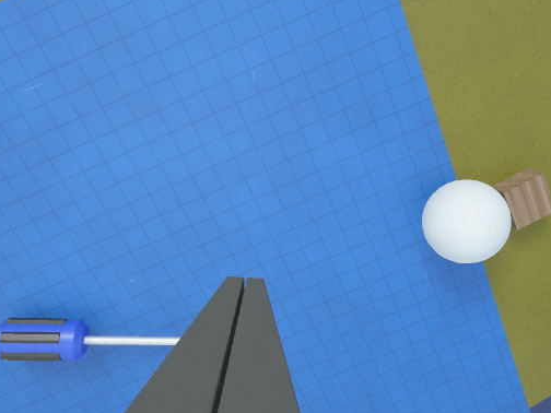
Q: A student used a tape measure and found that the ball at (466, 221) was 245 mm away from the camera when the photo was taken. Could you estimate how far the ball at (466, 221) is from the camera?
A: 245 mm
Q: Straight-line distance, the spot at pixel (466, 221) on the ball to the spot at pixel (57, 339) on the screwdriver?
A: around 232 mm
